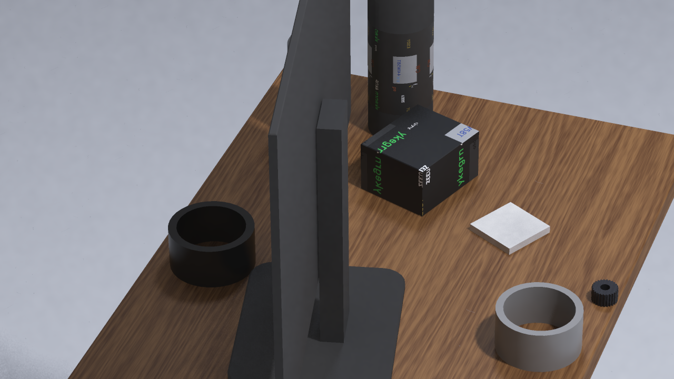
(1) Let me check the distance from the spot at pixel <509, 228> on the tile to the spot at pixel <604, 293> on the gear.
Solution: Straight-line distance, the spot at pixel <509, 228> on the tile to the spot at pixel <604, 293> on the gear: 0.5 ft.
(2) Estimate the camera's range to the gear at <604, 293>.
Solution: The gear at <604, 293> is at a depth of 10.2 ft.
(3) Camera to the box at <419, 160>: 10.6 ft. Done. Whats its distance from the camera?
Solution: Relative to the camera, the box at <419, 160> sits at a depth of 10.6 ft.
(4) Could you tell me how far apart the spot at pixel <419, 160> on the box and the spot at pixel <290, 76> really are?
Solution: In the real scene, the spot at pixel <419, 160> on the box and the spot at pixel <290, 76> are separated by 2 ft, point to point.
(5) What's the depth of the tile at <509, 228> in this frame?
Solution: Relative to the camera, the tile at <509, 228> sits at a depth of 10.5 ft.
